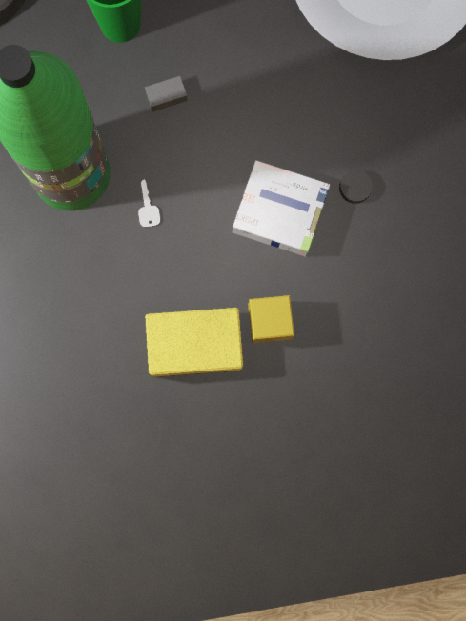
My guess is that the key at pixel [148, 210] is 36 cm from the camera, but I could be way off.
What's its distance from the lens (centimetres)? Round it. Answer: 103 cm
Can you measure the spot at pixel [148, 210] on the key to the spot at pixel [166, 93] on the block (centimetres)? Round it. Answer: 13 cm
